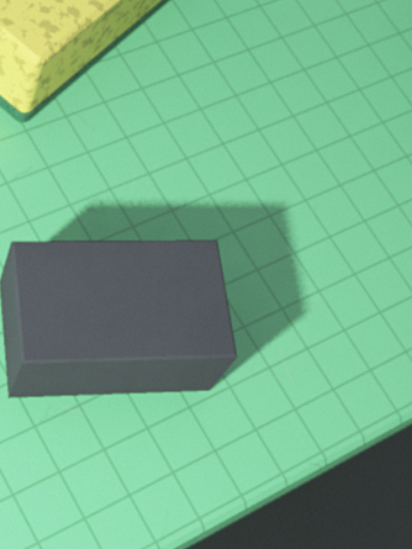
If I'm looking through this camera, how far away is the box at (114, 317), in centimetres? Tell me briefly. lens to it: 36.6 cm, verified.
No need to estimate: it's 36.6 cm.
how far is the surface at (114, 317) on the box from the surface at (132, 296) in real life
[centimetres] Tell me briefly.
It comes to 1 cm.
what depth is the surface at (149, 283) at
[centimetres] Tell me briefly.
It's 37.5 cm away.
